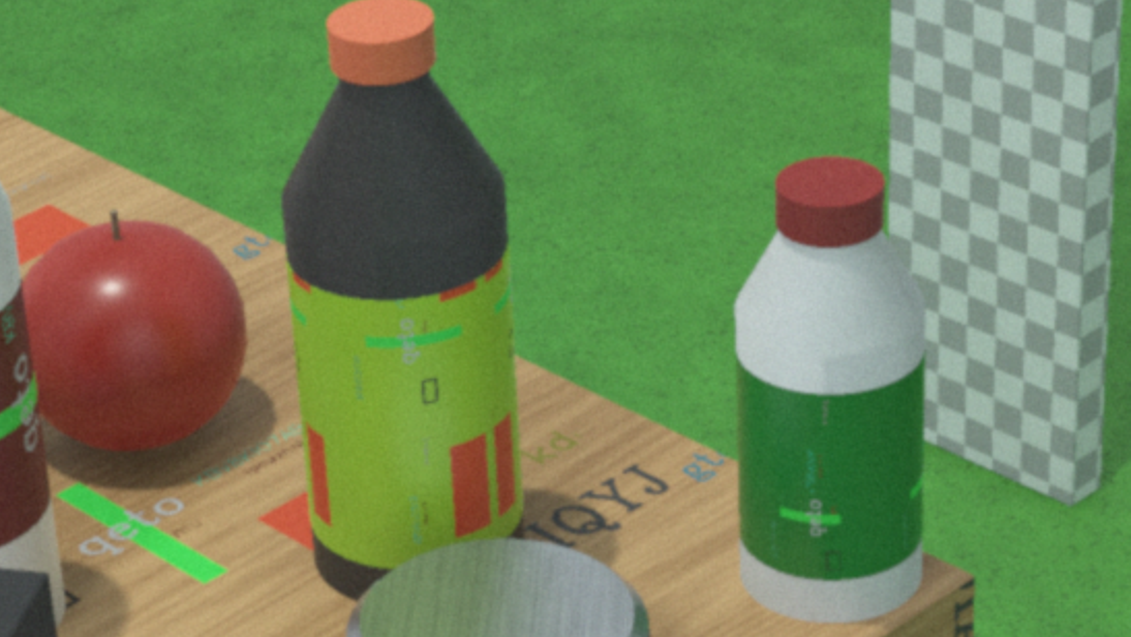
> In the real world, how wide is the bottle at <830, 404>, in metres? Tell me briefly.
That'd be about 0.052m.
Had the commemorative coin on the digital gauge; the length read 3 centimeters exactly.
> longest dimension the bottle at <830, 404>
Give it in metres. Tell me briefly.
Probably 0.138m.
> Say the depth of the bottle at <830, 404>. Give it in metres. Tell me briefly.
It's 0.984m away.
